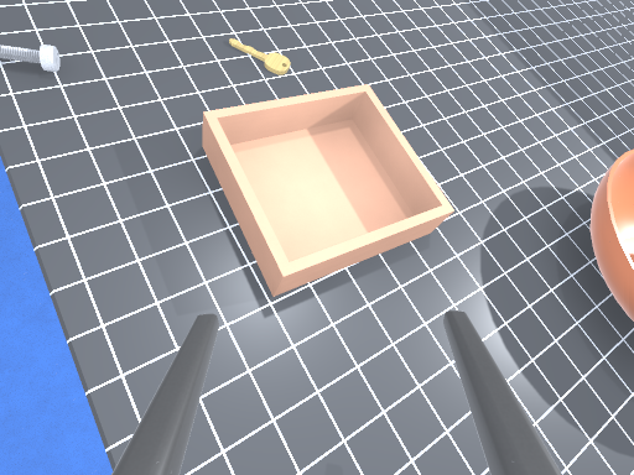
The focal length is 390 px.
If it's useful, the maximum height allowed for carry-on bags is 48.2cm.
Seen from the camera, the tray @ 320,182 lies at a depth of 26.5cm.
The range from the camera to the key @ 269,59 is 30.7cm.
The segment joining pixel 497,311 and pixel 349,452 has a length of 13.4cm.
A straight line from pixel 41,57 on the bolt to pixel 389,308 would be 26.2cm long.
